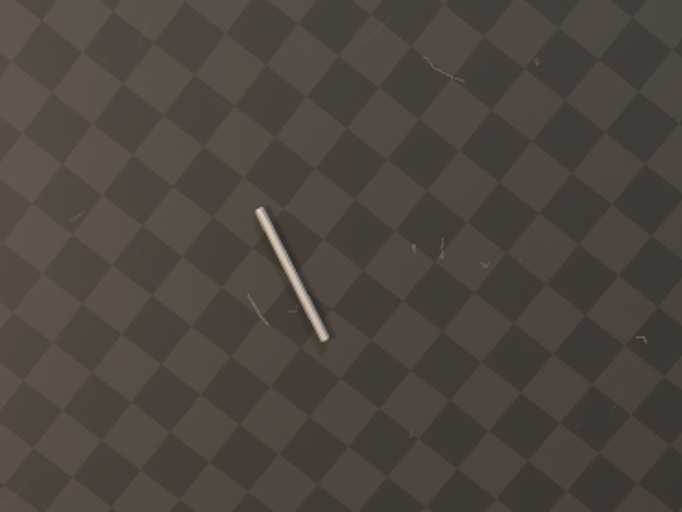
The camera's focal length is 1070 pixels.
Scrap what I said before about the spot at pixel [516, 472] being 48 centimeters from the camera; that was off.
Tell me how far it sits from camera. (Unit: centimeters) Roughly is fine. 35 centimeters.
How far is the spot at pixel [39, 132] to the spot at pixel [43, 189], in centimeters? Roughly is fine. 2 centimeters.
